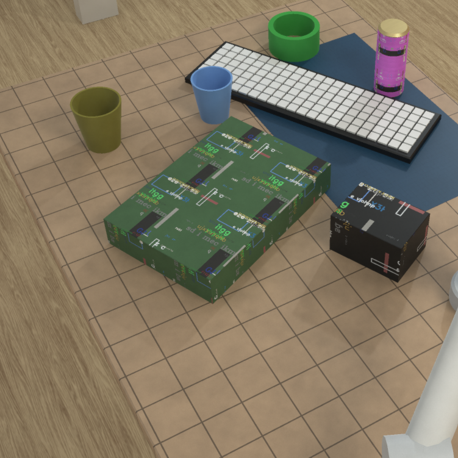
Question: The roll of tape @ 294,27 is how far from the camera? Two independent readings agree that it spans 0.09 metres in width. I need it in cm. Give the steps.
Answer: Actual size = 9.0 cm (your figure)
Edge pixels: (268, 36), (319, 36)
Size in pixels = 319 - 268 = 51 px
Focal length ≈ 880 px
Depth = focal length * actual size / size in pixels = 880 * 9.0 / 51 = 155.3 cm
